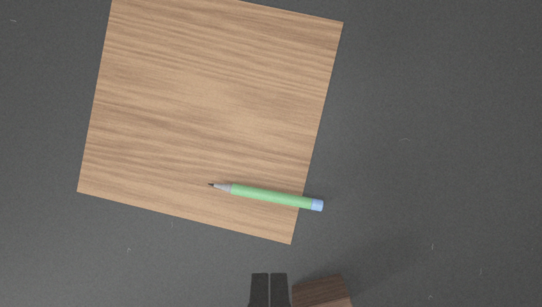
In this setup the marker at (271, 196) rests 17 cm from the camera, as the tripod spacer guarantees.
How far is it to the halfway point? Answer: 8.5 cm
